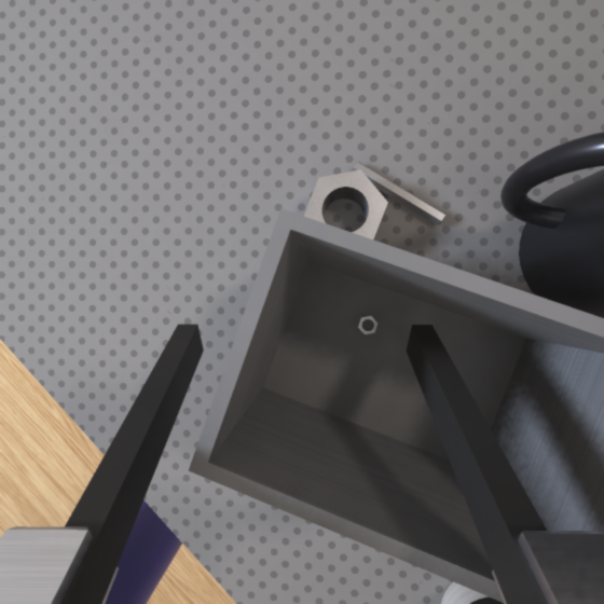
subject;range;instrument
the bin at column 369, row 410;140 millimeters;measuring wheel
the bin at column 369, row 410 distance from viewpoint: 140 millimeters
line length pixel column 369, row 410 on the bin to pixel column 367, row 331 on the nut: 35 millimeters
